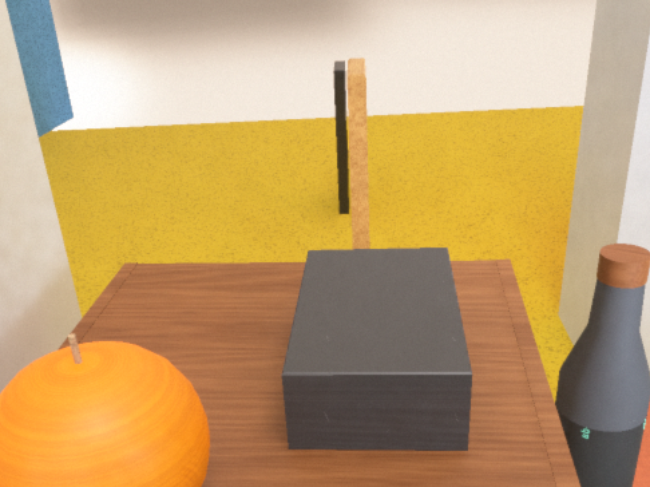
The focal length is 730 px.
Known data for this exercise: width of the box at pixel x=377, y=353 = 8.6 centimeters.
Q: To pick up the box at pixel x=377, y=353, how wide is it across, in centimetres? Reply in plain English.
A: The span of the box at pixel x=377, y=353 from edge to edge is 8.6 cm.
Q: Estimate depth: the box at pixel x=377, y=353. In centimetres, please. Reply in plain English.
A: The depth of the box at pixel x=377, y=353 is 35.1 cm.
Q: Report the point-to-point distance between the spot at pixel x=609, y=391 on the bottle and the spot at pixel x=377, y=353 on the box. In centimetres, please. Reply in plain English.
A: The distance from the spot at pixel x=609, y=391 on the bottle to the spot at pixel x=377, y=353 on the box is 29.1 cm.
